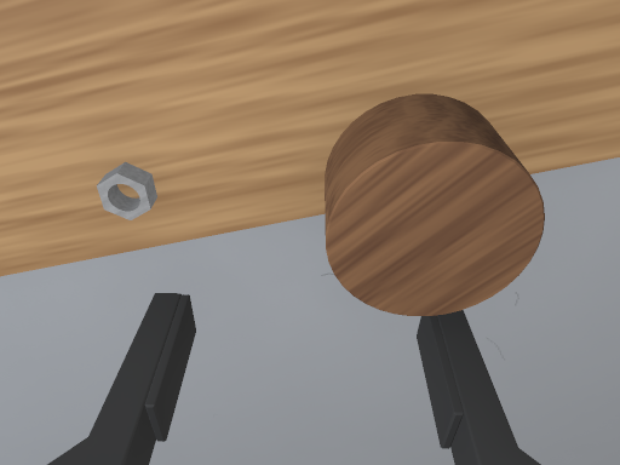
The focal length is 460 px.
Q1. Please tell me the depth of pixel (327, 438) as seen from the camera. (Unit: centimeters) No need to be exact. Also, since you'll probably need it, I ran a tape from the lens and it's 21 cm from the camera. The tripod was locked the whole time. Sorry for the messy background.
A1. 21 cm.

